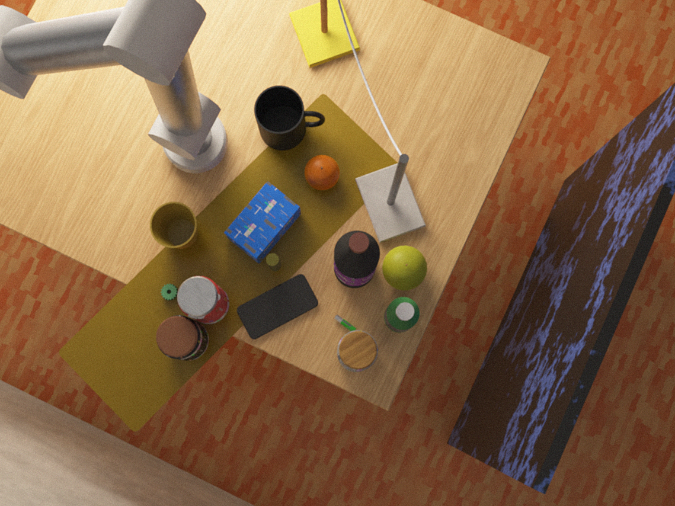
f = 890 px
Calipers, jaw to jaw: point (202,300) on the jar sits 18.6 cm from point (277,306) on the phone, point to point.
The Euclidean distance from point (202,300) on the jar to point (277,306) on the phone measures 18.6 cm.
